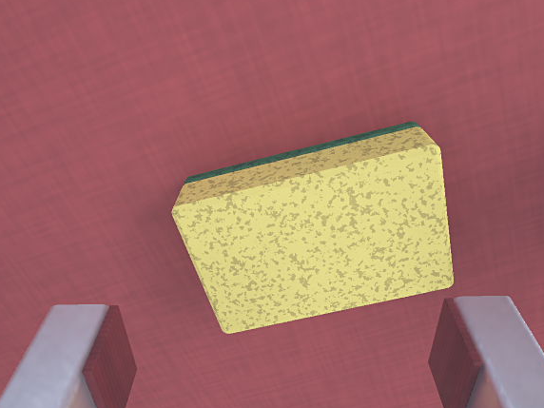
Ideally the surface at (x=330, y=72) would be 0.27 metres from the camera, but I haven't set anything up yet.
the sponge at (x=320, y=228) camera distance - 0.16 metres.
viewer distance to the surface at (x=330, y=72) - 0.16 metres.
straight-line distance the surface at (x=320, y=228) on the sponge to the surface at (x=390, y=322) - 0.09 metres.
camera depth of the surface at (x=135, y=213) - 0.19 metres.
